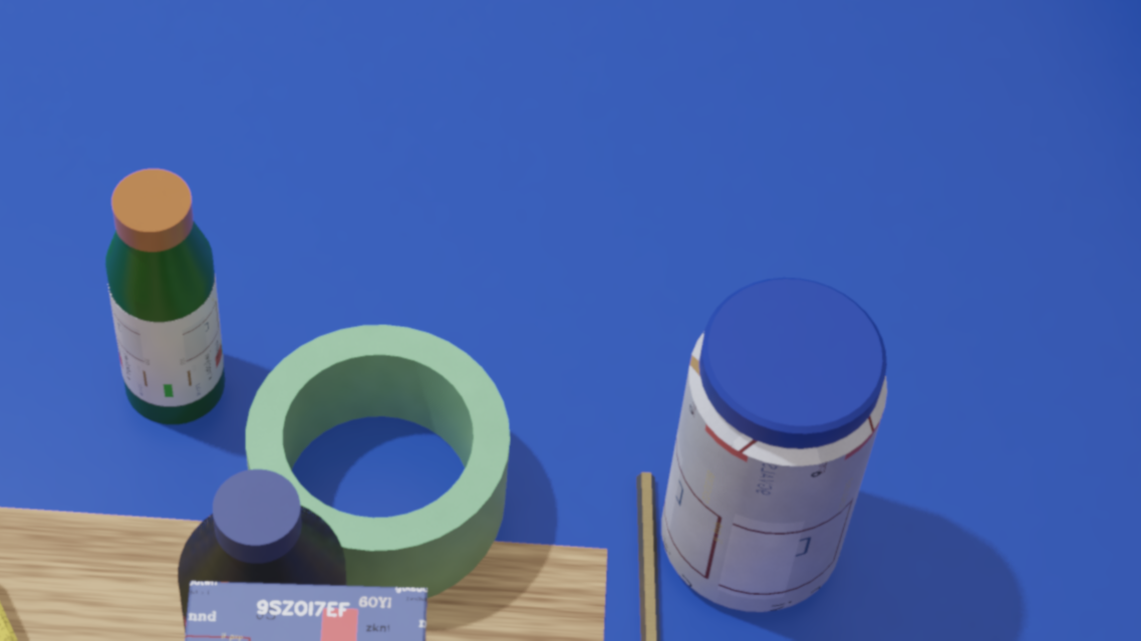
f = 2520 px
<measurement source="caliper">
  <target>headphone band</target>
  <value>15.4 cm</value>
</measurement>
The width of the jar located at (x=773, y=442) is 7.2 cm.
